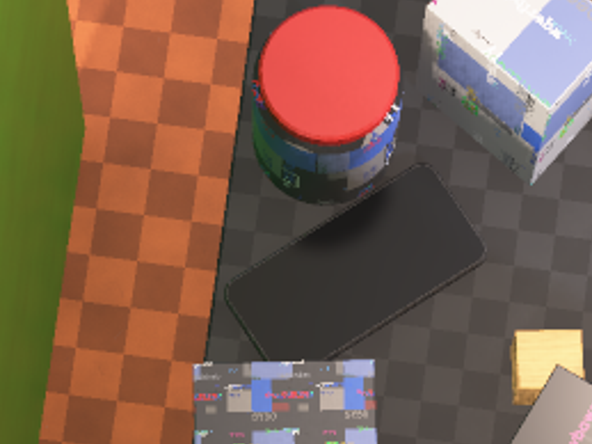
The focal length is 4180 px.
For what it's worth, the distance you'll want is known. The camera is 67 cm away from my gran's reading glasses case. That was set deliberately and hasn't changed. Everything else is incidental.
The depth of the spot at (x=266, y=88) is 239 cm.
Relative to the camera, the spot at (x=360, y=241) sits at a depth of 251 cm.
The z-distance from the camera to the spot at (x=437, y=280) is 250 cm.
